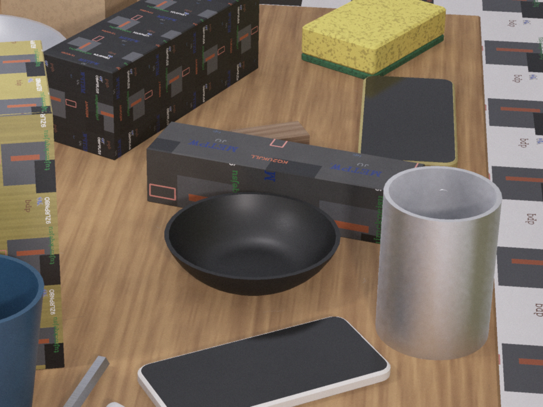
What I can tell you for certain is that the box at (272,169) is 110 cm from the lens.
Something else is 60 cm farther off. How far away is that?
170 cm.
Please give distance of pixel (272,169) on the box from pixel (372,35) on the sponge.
27.1 cm.
